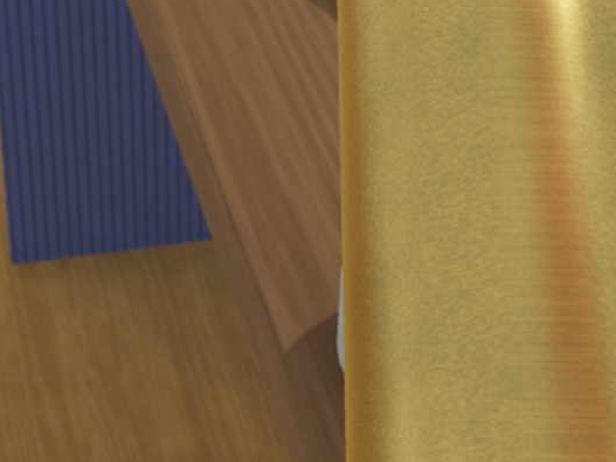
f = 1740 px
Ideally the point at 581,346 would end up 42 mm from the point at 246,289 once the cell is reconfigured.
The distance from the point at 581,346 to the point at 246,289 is 324 mm.
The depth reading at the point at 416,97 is 281 mm.
